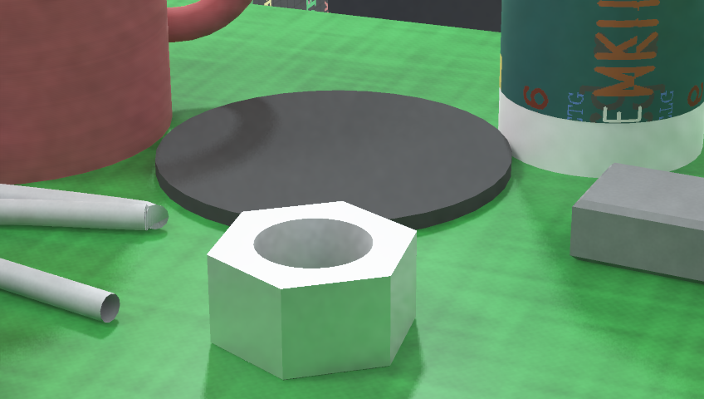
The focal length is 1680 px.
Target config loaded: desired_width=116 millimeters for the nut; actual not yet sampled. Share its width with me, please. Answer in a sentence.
In reality, the nut is 43 millimeters wide.
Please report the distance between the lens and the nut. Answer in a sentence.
In camera coordinates, the nut has a depth of 330 millimeters.
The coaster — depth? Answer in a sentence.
The depth of the coaster is 434 millimeters.
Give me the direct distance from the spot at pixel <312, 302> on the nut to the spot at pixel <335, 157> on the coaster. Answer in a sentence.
The segment joining the spot at pixel <312, 302> on the nut and the spot at pixel <335, 157> on the coaster has a length of 108 millimeters.
